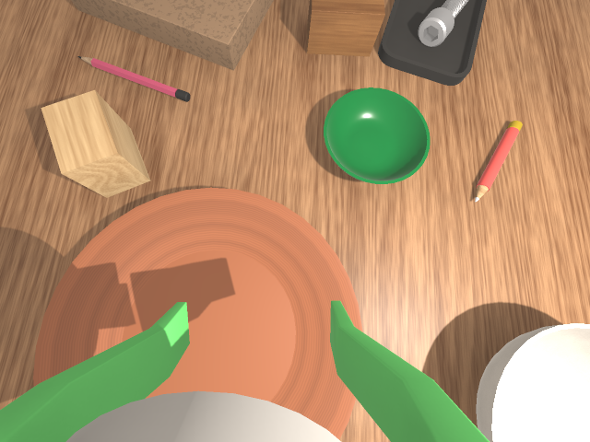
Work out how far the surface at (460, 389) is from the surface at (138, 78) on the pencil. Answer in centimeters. 41.6
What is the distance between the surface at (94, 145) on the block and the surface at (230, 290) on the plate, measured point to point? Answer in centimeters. 15.6
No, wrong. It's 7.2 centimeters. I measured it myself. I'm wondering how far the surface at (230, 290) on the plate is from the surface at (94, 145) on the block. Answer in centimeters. 7.2
